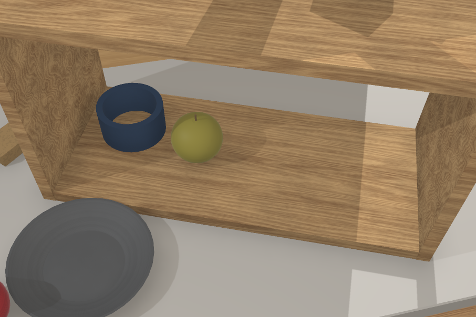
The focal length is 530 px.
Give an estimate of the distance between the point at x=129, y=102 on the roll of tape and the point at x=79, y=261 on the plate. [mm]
259 millimetres
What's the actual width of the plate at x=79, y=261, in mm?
175 millimetres
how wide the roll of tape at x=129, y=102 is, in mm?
90 millimetres
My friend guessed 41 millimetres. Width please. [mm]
90 millimetres
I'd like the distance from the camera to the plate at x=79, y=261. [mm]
661 millimetres
